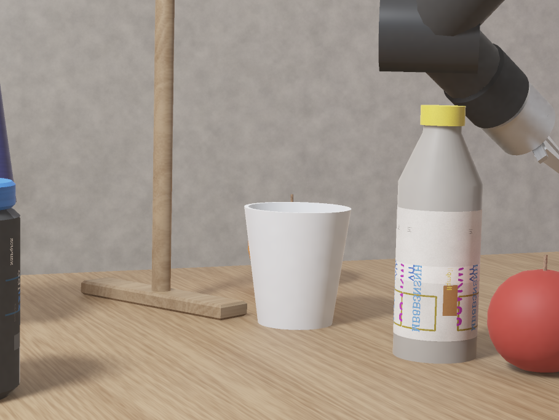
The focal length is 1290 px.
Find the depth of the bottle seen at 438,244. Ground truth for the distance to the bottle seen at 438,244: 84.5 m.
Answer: That 84.5 m doesn't fit this picture. I'd estimate 84.5 cm.
